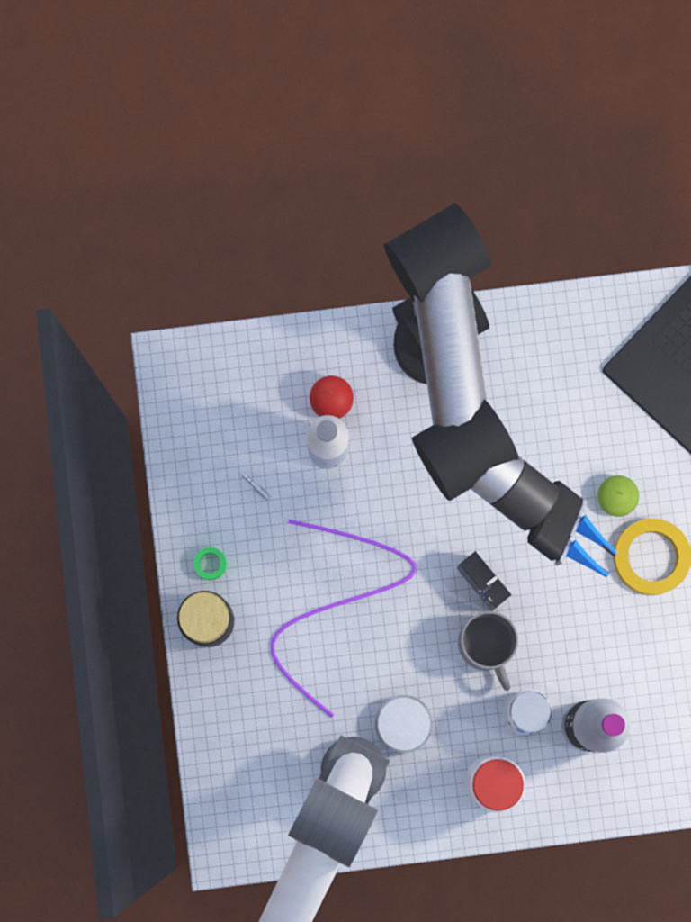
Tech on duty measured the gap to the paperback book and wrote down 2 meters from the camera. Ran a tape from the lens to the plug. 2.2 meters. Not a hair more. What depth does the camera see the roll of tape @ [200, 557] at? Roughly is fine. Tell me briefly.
Depth: 2.2 meters.
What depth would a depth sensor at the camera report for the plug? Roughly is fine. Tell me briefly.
That's given as 2.2 meters.
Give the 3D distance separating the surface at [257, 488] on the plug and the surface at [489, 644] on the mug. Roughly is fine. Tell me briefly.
I get 0.3 meters.
